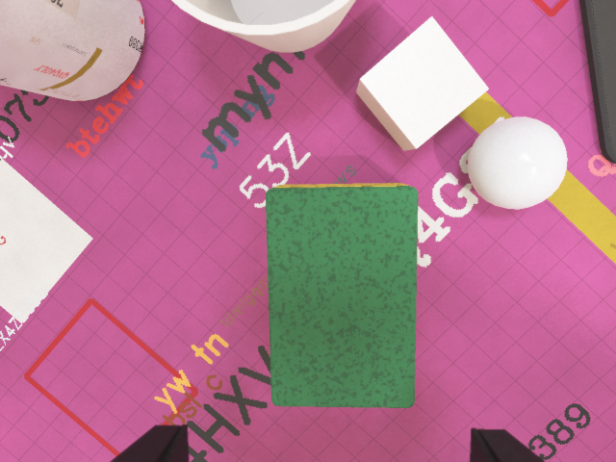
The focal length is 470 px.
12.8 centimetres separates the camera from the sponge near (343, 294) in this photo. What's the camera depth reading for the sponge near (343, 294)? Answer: 12.8 centimetres
